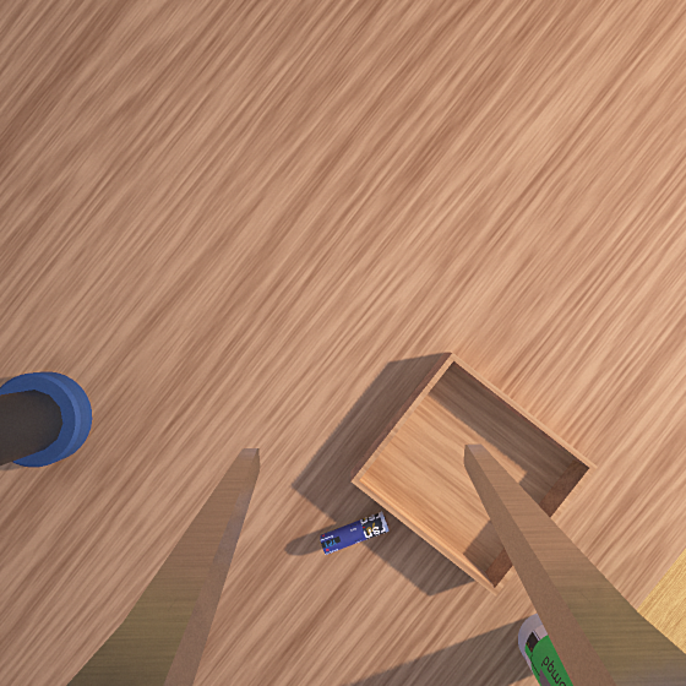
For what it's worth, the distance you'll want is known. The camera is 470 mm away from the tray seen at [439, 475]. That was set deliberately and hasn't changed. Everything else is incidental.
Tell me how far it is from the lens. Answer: 470 mm
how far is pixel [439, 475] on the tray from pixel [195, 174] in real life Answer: 466 mm
